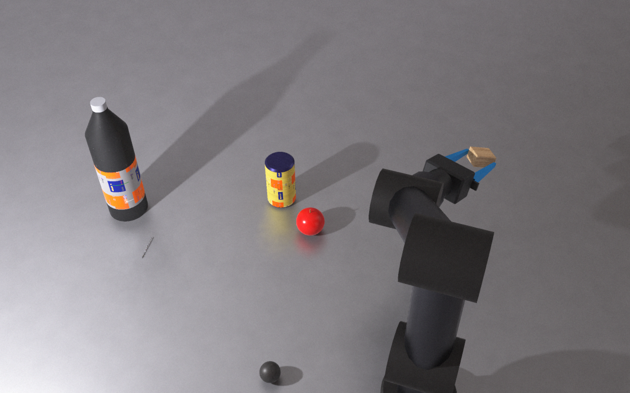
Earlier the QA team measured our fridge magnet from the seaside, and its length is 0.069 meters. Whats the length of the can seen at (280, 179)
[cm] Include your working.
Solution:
Distance ≈ 160.0 cm
Endpoints: (279, 151), (281, 207)
Apparent size = sqrt((281 - 279)^2 + (207 - 151)^2) = 56 px
Focal length ≈ 710 px
Physical size = distance * apparent size / focal length = 160.0 * 56 / 710 = 12.6 cm
